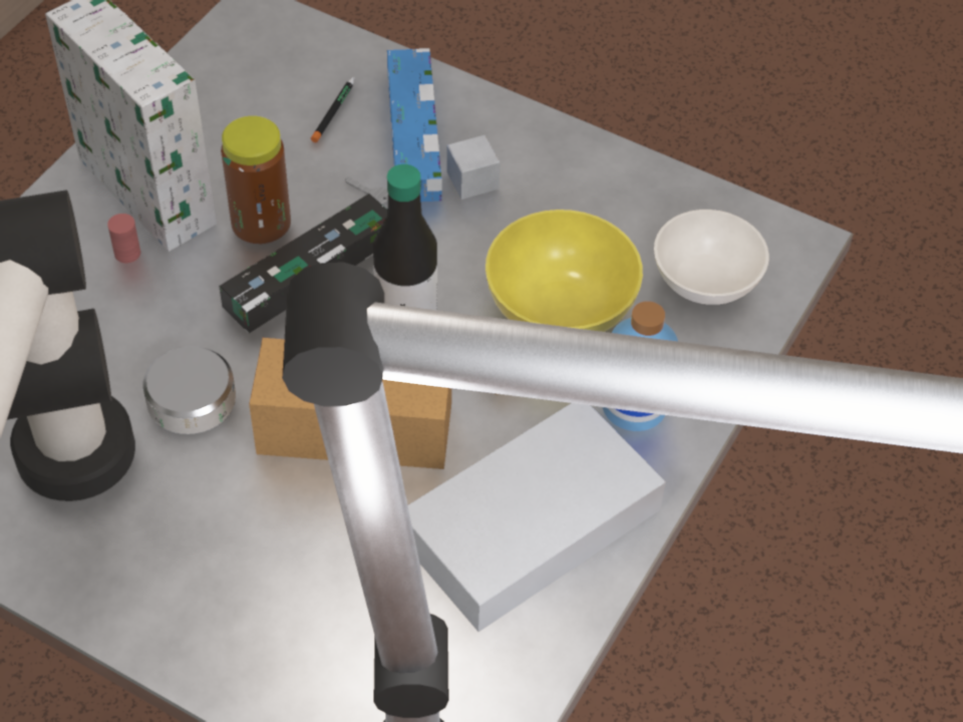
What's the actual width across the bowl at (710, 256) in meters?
0.11 m

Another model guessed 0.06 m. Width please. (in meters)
0.11 m

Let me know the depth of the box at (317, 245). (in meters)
1.73 m

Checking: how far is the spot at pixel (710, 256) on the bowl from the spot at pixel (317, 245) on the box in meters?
0.4 m

